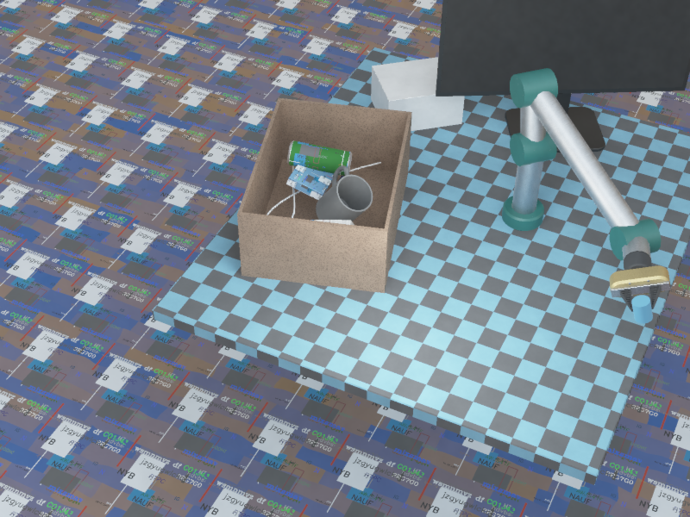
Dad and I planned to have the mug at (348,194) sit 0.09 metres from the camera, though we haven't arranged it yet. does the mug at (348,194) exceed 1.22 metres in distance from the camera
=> yes
